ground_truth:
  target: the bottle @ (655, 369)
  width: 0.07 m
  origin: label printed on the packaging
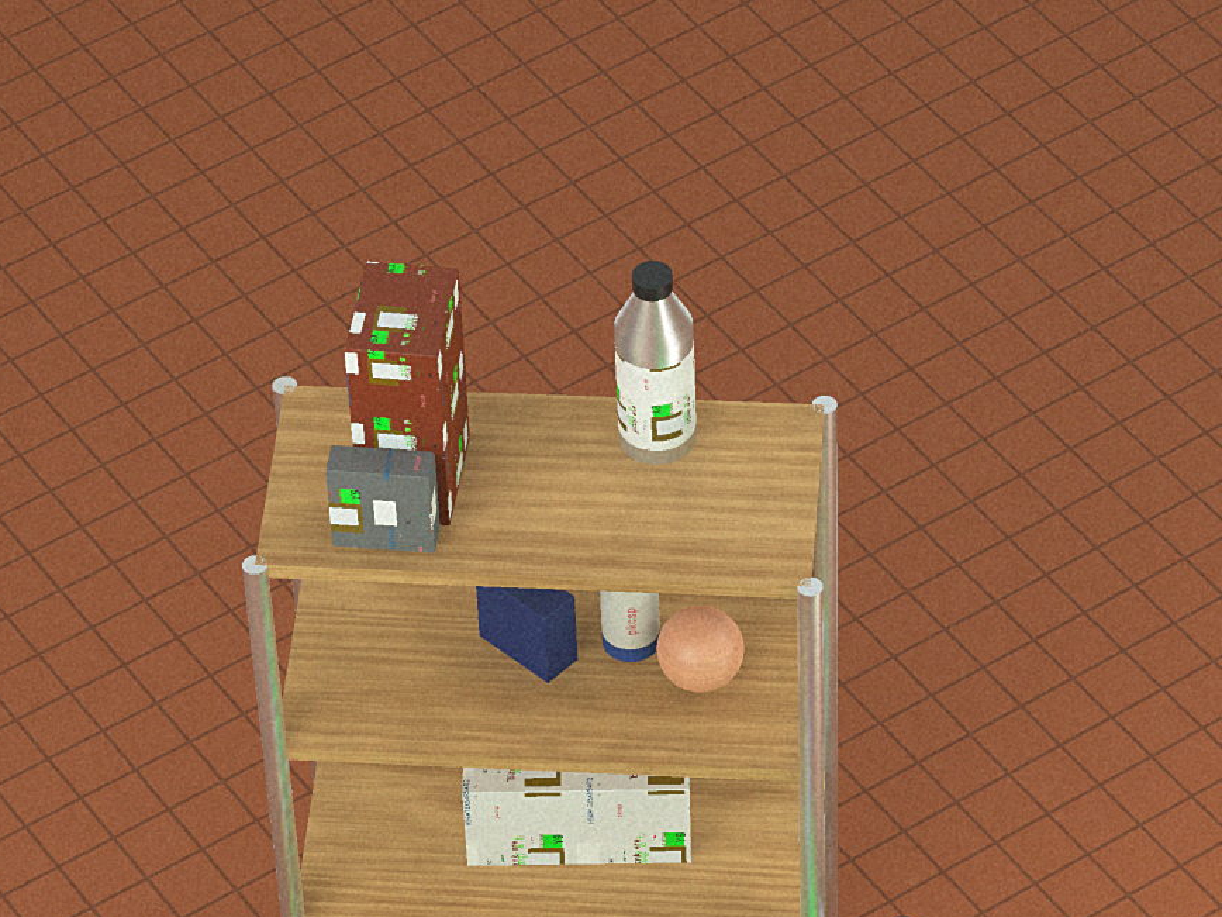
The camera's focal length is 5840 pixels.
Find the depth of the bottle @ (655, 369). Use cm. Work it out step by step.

Real size = 7.0 cm (your figure)
Edge pixels: (615, 363), (692, 361)
Size in the image = √((692 − 615)² + (363 − 361)²) = 77 px
Distance from the camera = focal length × real size / size in the image = 5840 × 7.0 / 77 = 530.9 cm
